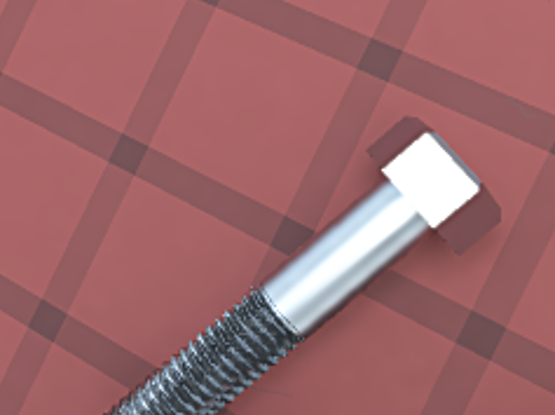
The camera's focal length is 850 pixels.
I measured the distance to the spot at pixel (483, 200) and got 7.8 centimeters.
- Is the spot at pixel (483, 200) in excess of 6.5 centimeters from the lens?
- yes
